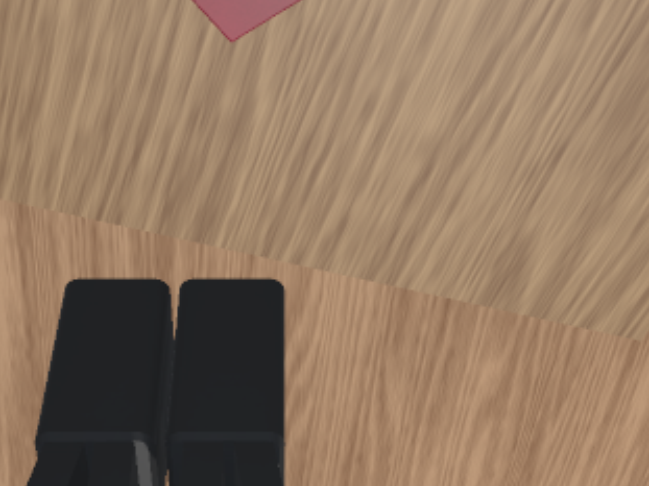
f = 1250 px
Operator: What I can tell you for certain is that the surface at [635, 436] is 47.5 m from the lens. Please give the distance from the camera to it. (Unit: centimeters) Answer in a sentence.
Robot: About 47.5 centimeters, going by the photo. Is 47.5 m a typo?
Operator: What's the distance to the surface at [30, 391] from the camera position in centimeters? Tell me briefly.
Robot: Approximately 45.3 centimeters.
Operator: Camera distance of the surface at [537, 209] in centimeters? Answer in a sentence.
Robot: Its depth is about 39.3 centimeters.
